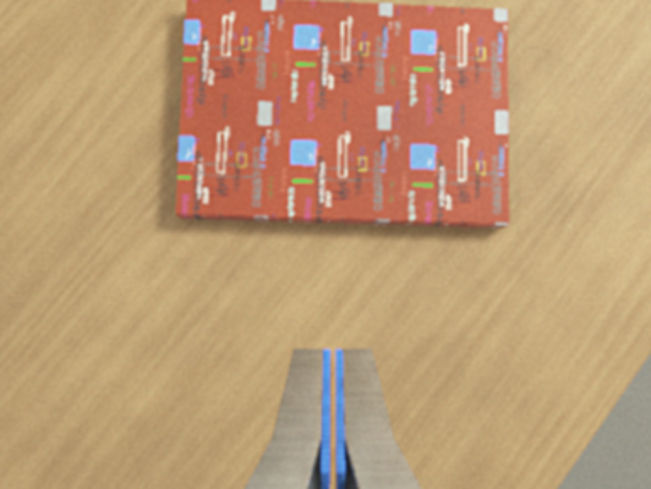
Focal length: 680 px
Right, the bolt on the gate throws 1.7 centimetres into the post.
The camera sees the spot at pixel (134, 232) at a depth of 40.2 centimetres.
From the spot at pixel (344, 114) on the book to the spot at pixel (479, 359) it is 16.4 centimetres.
